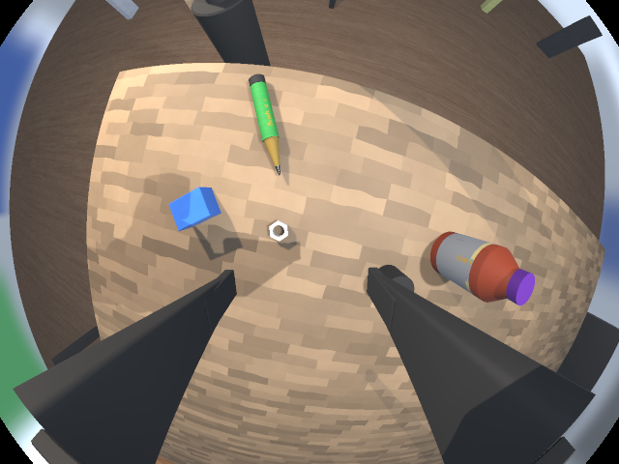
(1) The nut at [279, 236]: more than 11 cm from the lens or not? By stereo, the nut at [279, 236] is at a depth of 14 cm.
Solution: yep
